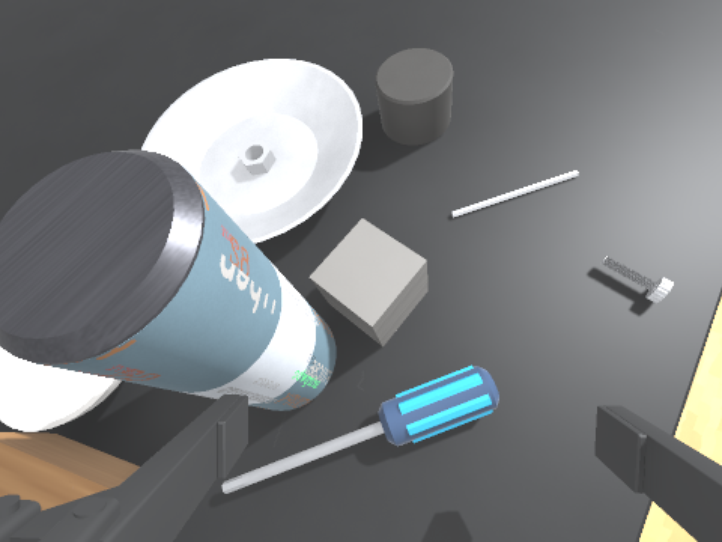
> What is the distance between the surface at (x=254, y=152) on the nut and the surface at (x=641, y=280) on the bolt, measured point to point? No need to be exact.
9 inches
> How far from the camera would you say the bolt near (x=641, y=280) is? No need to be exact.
7 inches
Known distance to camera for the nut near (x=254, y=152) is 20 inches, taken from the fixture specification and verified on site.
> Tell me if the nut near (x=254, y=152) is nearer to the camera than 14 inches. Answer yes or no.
no
